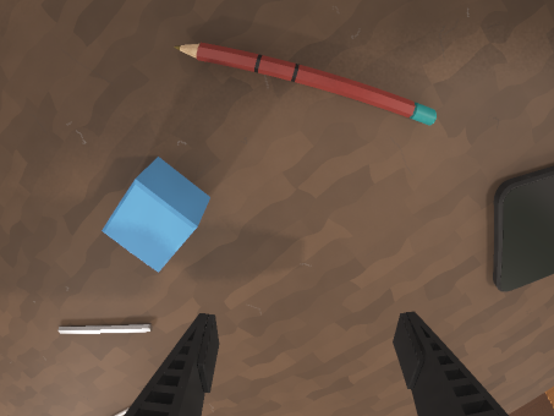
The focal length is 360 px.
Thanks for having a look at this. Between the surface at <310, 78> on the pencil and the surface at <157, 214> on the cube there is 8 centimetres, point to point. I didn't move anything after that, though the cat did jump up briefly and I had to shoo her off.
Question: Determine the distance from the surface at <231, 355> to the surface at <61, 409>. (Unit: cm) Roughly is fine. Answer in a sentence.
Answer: It comes to 21 centimetres.

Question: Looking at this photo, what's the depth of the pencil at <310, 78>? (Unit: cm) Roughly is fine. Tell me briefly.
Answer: Depth: 13 centimetres.

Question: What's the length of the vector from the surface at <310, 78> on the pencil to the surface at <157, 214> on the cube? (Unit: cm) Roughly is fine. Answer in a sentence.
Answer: No need to estimate: it's 8 centimetres.

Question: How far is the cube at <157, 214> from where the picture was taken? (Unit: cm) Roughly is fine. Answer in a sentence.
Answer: It's 13 centimetres away.

